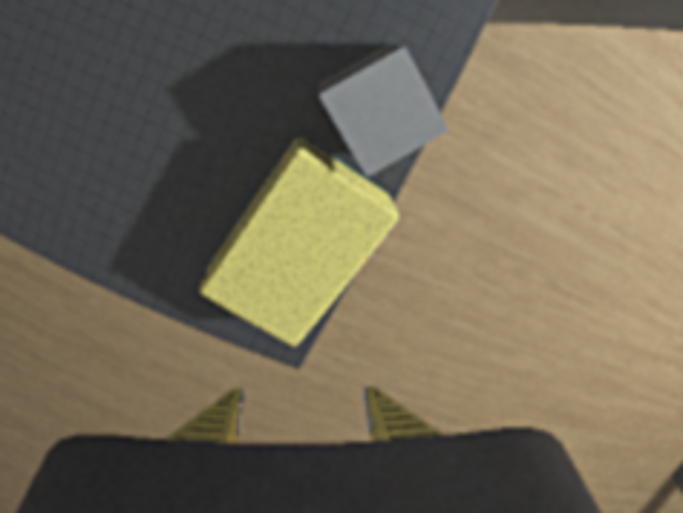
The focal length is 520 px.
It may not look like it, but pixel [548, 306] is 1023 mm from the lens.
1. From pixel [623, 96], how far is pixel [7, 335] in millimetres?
about 1381 mm
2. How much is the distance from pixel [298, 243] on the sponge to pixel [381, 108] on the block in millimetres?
about 75 mm
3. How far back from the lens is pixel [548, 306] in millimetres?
1023 mm
